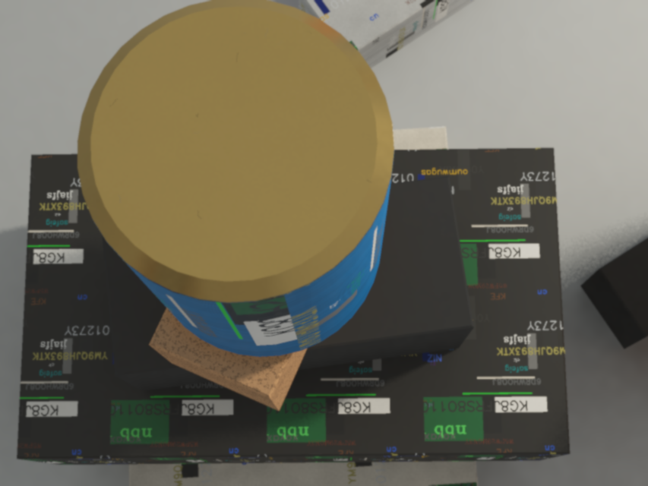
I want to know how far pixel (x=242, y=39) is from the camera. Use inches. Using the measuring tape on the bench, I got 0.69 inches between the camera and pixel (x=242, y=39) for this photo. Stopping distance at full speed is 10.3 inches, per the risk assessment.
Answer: That 0.69 inches doesn't fit this picture. I'd estimate 10.8 inches.
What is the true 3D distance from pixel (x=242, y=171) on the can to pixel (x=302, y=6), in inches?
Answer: 13.6 inches
